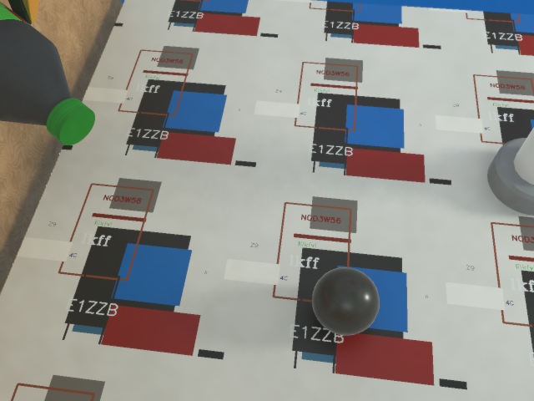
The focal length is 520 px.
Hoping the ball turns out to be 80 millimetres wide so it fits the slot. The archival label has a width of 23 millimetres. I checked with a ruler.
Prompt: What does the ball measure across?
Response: 63 millimetres or so.

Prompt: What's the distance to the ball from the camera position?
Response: 485 millimetres from the camera.

